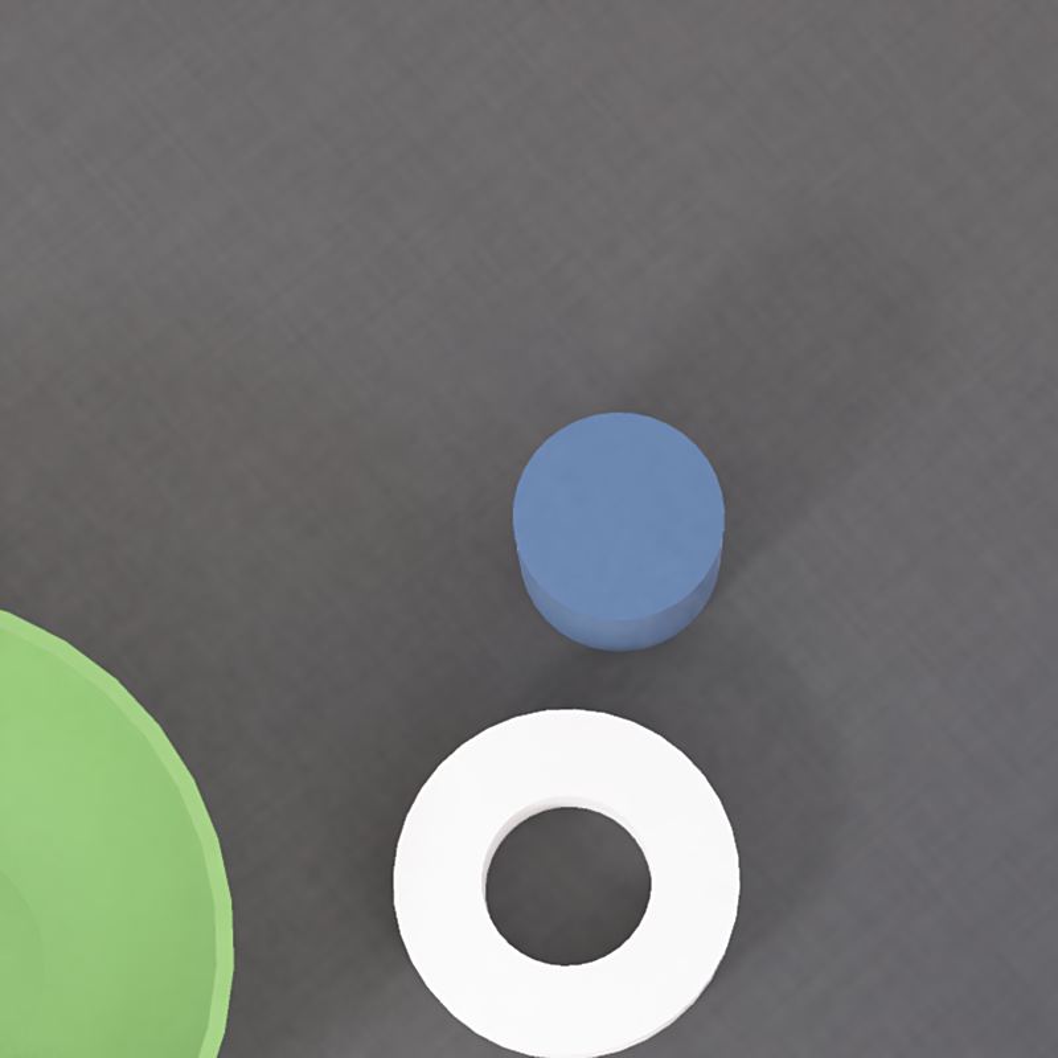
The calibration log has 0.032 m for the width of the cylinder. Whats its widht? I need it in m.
0.032 m
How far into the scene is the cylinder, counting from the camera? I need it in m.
0.601 m
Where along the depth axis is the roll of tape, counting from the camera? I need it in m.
0.61 m
